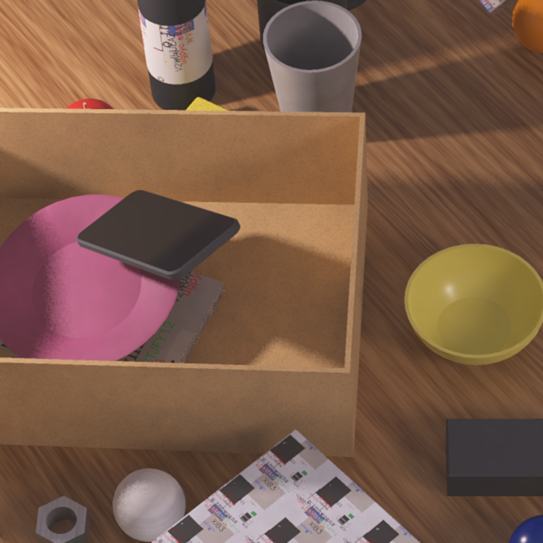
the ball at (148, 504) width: 0.06 m
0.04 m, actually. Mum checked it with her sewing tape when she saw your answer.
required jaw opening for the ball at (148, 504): 0.04 m
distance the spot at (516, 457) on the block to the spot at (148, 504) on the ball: 0.21 m
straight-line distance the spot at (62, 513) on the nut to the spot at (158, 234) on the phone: 0.17 m
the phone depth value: 1.18 m
